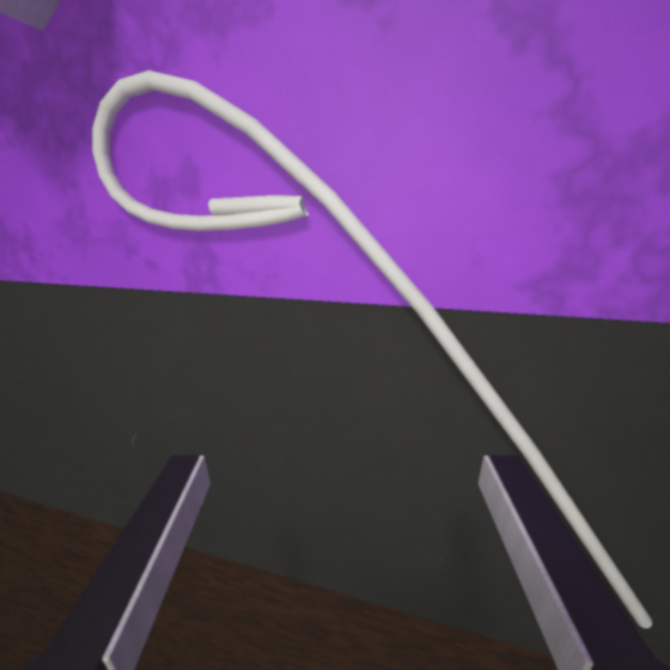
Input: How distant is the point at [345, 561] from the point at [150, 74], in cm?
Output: about 23.2 cm
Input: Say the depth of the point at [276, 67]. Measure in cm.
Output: about 11.8 cm
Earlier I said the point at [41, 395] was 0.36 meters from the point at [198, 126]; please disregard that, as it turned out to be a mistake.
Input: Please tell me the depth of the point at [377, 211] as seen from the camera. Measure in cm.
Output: about 12.6 cm
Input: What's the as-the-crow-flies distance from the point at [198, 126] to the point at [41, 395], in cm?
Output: about 17.9 cm
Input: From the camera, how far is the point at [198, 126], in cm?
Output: about 13.1 cm
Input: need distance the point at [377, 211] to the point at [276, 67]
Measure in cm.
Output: about 5.6 cm
